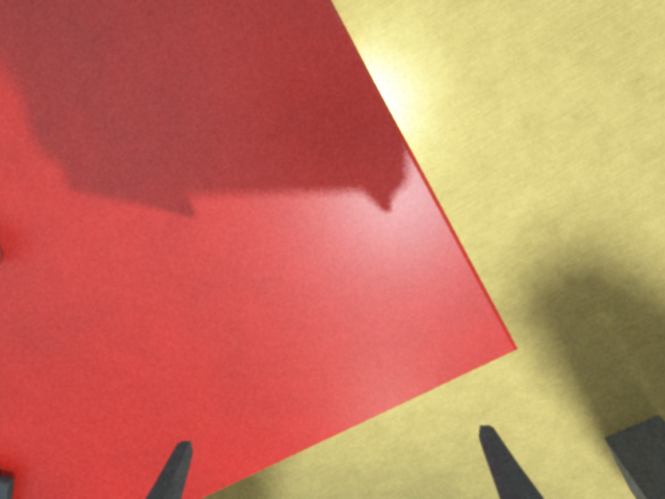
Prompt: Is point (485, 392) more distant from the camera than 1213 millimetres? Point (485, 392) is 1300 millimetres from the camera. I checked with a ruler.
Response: yes

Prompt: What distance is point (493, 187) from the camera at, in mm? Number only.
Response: 1086

